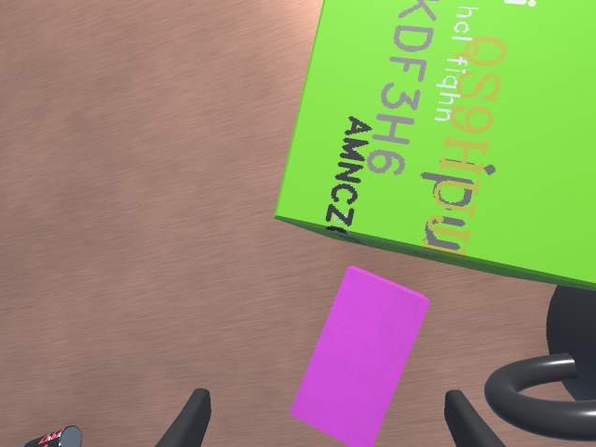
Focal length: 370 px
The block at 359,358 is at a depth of 0.151 m.
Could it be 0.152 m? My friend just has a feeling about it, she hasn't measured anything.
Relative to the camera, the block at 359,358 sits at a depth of 0.151 m.
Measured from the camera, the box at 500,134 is 0.079 m away.
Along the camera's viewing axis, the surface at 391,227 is 0.082 m out.
